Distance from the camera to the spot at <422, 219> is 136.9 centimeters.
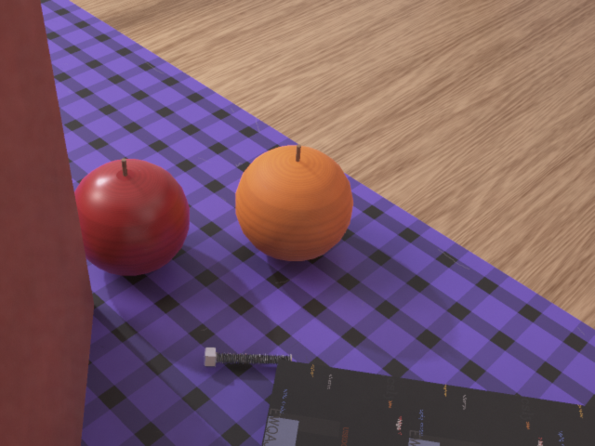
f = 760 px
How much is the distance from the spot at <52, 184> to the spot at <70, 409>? I get 8.2 centimeters.
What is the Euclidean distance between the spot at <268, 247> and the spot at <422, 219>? I get 104.5 centimeters.
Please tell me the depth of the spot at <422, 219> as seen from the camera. 136.9 centimeters.
